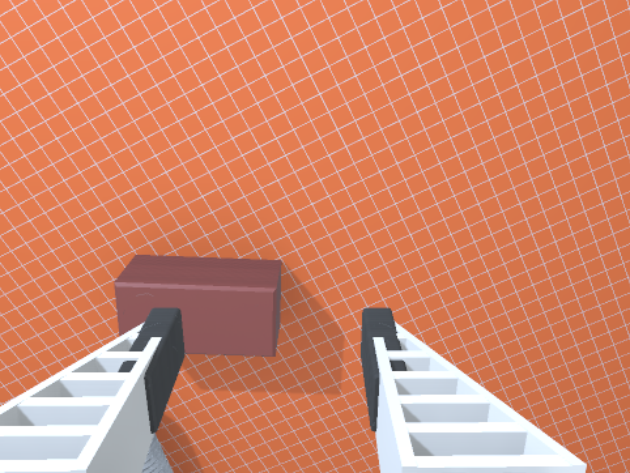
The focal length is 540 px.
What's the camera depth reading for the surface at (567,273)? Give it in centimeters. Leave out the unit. 24.7
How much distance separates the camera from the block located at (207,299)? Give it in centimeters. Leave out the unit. 22.2
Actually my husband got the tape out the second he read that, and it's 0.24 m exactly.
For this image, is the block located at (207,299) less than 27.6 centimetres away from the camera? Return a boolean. True
